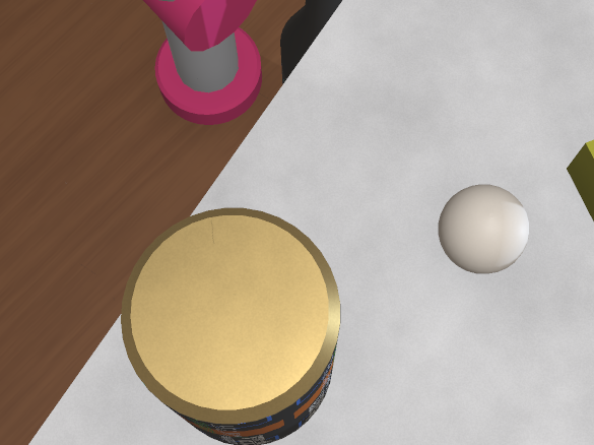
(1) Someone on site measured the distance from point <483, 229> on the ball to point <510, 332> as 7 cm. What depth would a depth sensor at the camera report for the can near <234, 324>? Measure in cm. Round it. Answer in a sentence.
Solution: That's 38 cm.
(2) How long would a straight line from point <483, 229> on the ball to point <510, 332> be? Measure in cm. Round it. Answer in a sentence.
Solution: That's given as 7 cm.
